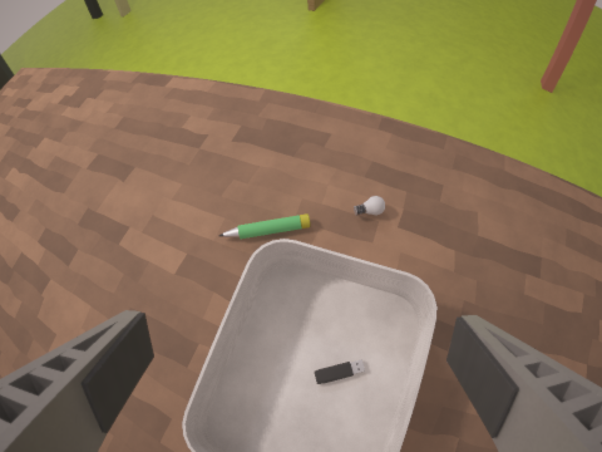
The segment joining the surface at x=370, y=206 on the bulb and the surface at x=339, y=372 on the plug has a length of 18.3 cm.
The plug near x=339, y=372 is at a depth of 29.9 cm.
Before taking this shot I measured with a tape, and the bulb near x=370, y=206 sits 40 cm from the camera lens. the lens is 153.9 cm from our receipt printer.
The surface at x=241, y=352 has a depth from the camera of 34.3 cm.
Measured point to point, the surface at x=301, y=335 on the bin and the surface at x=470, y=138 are 139.8 cm apart.
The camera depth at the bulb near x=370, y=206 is 40 cm.
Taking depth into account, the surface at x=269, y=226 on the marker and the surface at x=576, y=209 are 46.4 cm apart.
